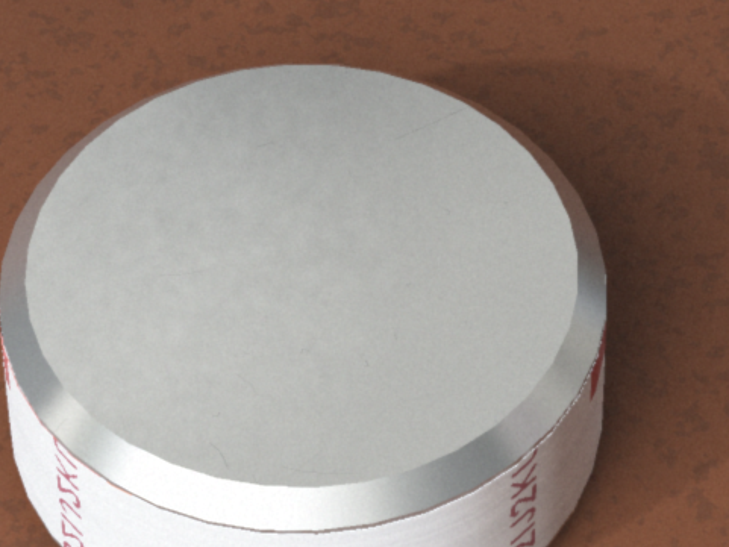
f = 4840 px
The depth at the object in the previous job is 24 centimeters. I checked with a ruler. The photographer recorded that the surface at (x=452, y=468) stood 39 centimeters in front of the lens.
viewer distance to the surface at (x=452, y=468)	39 centimeters
